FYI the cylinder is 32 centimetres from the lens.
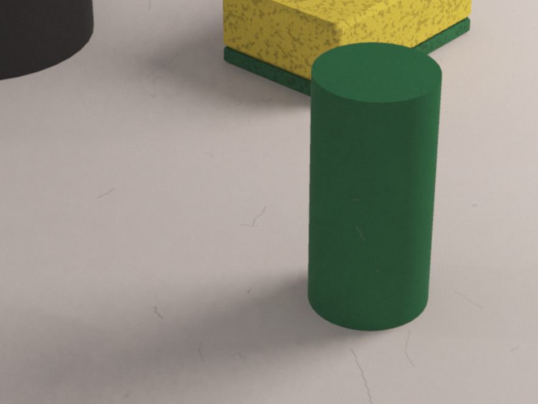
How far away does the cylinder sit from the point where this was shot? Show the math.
Depth ≈ 32.0 cm (given)
No estimate is needed, so the answer is 32.0 cm.
